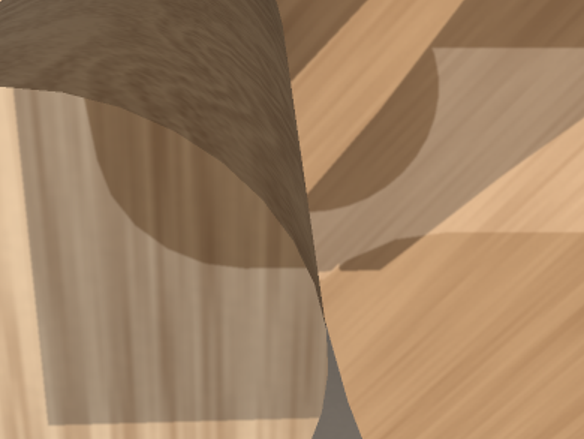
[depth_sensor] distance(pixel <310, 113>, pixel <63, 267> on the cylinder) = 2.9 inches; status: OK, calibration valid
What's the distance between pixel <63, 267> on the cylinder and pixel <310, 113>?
2.9 inches

